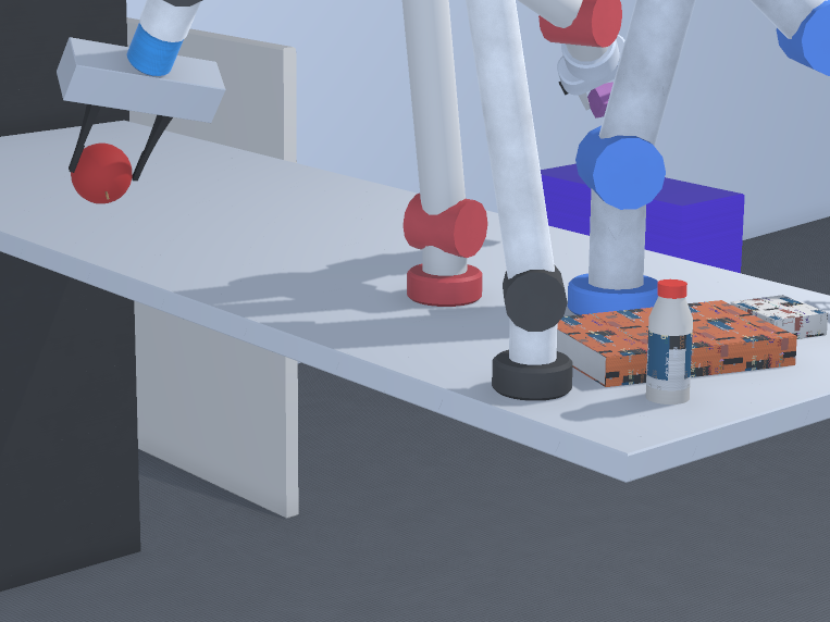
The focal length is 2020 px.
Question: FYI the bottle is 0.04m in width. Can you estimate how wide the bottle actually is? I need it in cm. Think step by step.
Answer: Actual size ≈ 4.0 cm (as stated)
No estimate is needed, so the answer is 4.0 cm.
